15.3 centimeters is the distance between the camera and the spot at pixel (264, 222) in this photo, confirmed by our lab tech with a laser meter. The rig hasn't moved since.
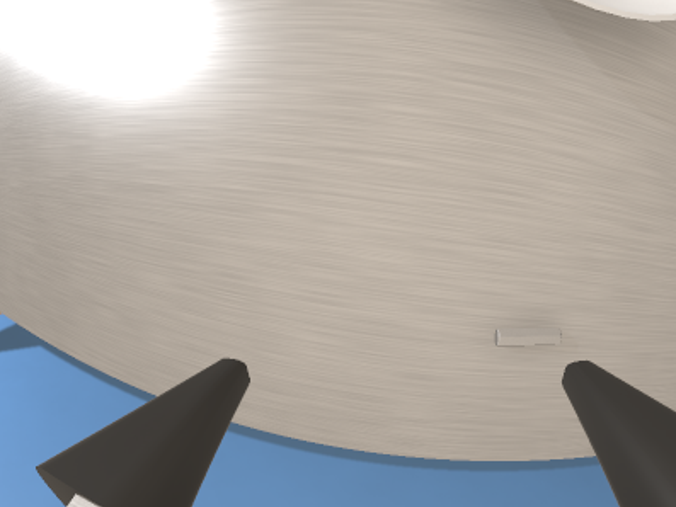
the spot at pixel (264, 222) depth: 15.3 centimeters
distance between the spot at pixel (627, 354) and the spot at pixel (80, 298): 31.5 centimeters
